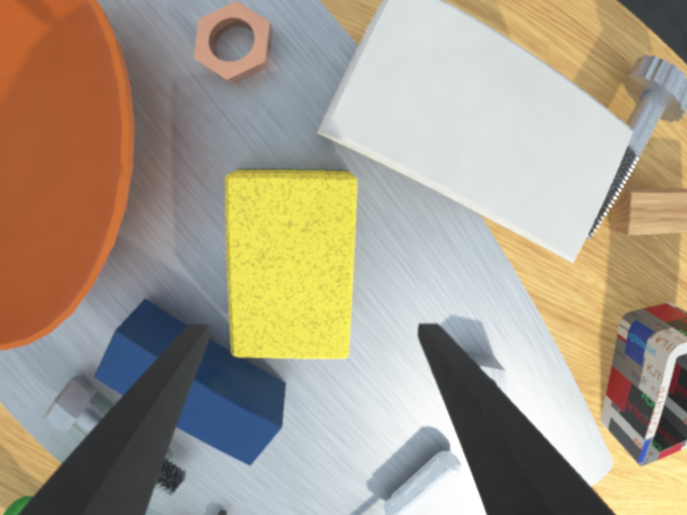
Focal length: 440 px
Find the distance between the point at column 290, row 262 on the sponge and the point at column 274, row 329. 3.3cm
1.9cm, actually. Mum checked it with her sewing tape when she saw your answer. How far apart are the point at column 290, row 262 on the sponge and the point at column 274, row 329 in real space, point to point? 1.9cm
